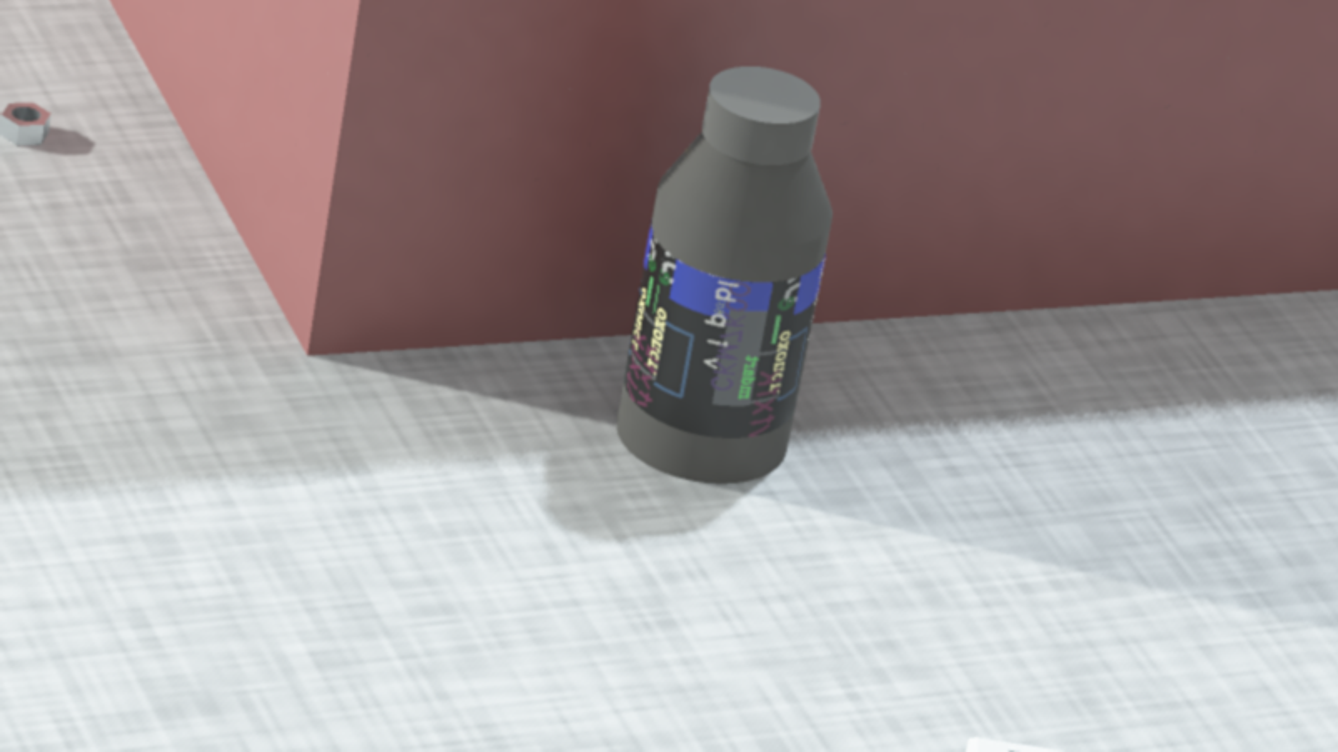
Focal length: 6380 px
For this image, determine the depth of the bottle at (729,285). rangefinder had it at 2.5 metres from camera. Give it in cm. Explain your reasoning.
Depth = 250.0 cm (given)
So the depth is 250.0 cm.
